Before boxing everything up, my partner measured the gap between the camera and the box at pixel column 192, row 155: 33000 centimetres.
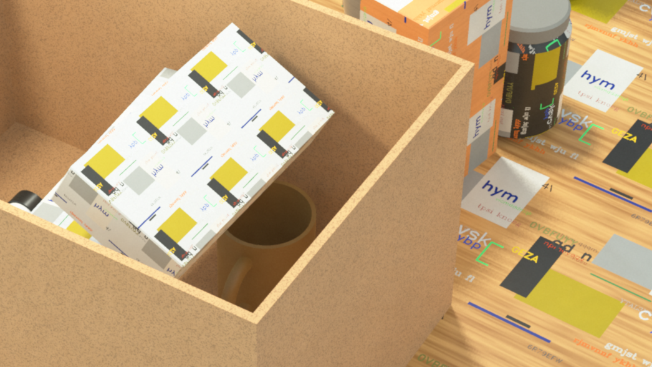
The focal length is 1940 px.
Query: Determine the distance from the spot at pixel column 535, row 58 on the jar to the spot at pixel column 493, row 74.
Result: 4 centimetres
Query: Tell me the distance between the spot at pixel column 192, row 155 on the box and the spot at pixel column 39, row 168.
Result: 30 centimetres
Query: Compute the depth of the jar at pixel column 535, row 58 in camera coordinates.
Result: 143.7 centimetres
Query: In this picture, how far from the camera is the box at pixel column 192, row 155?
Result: That 33000 centimetres doesn't fit this picture. I'd estimate 118.8 centimetres.
